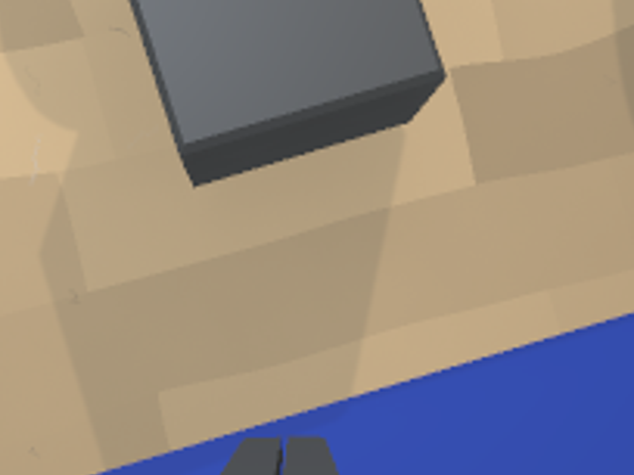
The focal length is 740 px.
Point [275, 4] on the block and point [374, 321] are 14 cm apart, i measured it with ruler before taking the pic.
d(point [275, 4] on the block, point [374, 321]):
14 cm
